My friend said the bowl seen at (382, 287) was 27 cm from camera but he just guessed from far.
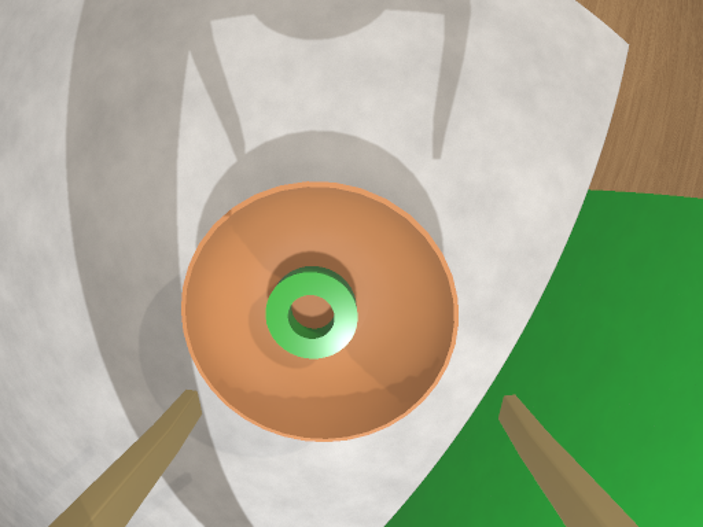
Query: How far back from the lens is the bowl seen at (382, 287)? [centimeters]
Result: 25.2 cm
